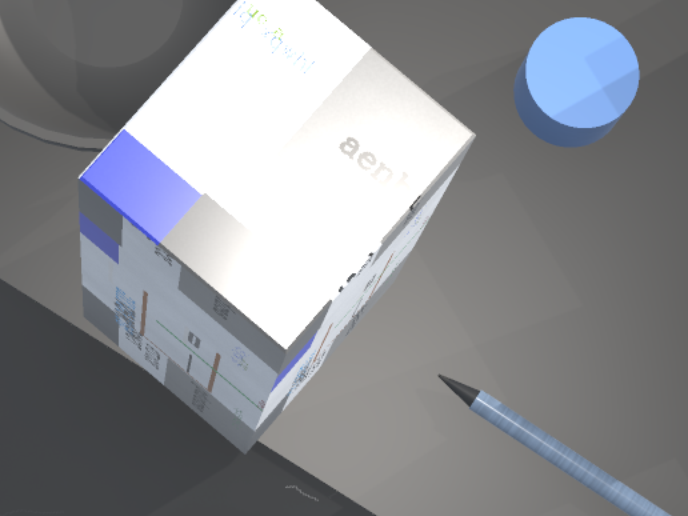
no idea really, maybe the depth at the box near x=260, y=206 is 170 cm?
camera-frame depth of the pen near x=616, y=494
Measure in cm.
80.8 cm
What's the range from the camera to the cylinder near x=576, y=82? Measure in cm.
81.6 cm
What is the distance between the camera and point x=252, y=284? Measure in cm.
62.9 cm
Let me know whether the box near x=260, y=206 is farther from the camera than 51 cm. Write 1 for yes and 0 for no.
1
